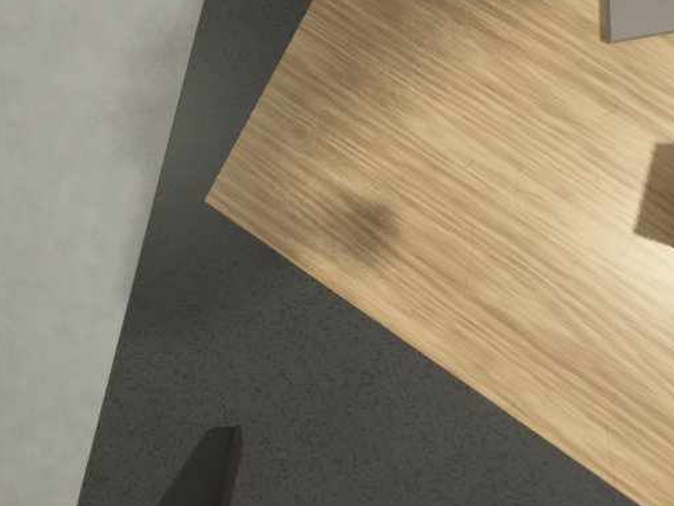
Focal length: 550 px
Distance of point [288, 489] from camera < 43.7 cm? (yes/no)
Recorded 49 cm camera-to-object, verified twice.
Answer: No
